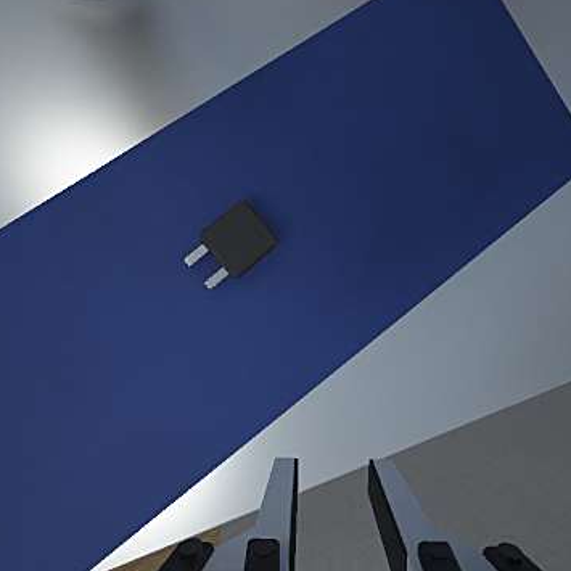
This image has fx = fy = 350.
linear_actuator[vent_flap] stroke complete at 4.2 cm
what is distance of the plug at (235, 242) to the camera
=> approximately 26.3 cm
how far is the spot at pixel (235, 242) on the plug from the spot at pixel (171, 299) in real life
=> approximately 6.5 cm
